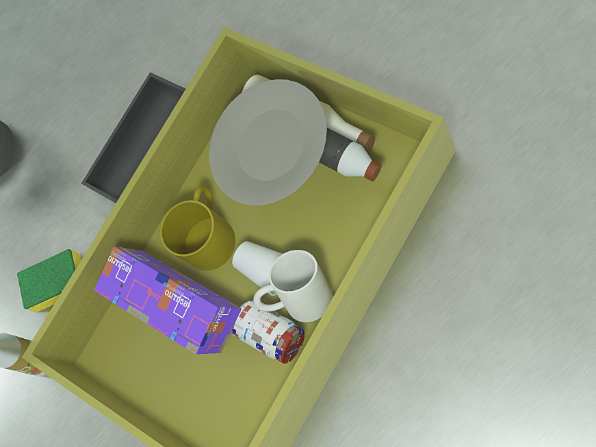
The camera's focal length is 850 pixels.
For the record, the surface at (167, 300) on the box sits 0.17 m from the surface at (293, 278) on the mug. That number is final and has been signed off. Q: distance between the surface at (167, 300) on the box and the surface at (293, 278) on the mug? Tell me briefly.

0.17 m

